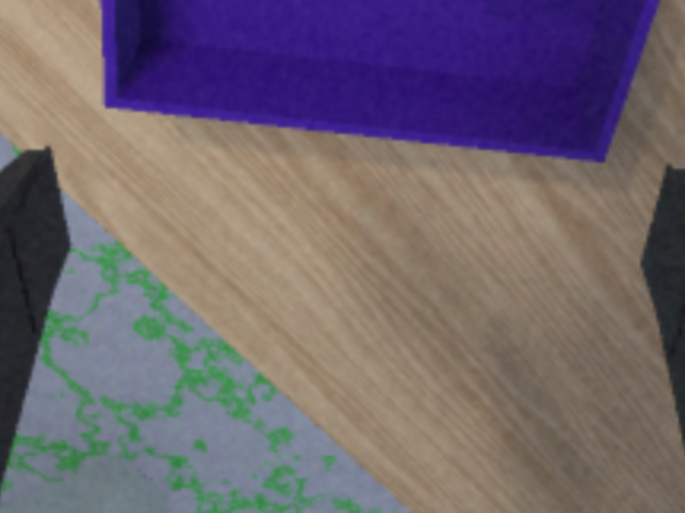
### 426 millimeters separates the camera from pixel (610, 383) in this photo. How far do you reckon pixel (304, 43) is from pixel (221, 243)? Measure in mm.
Around 99 millimeters.

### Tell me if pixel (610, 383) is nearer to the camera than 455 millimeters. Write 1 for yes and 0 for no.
1

